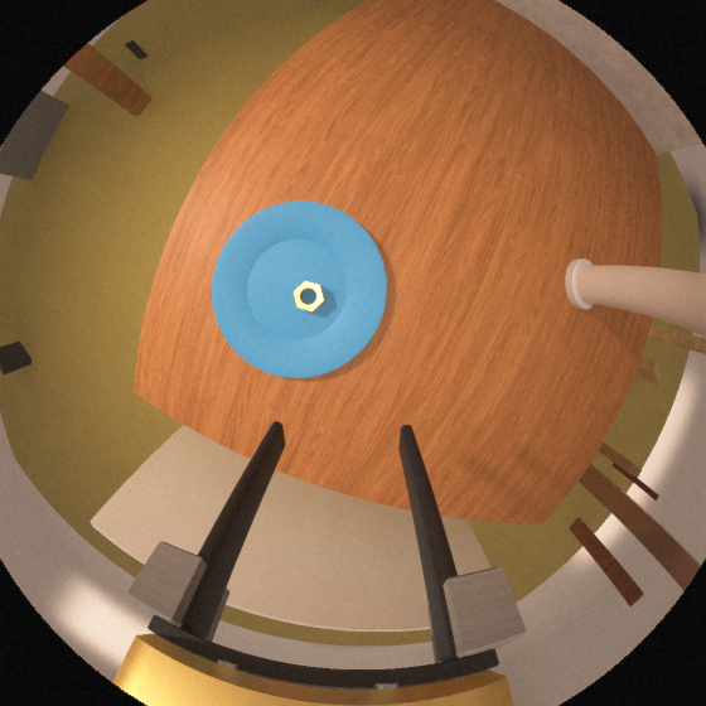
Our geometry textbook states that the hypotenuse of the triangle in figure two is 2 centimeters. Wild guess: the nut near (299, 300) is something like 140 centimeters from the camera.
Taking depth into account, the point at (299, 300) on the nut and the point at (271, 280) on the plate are 4.9 centimeters apart.
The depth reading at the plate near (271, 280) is 29.7 centimeters.
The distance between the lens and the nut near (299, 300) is 28.8 centimeters.
